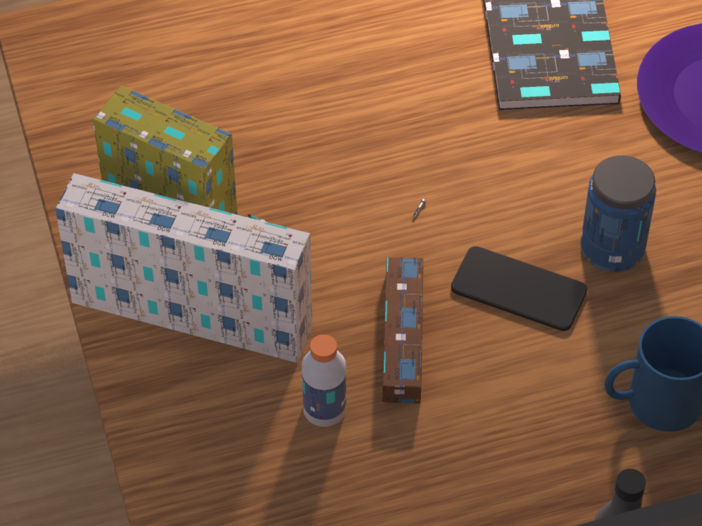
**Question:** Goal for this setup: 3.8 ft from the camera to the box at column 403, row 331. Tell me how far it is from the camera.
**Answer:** The box at column 403, row 331 sits about 8.3 ft away.

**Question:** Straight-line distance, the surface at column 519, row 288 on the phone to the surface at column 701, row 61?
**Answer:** Estimated: 1.5 ft.

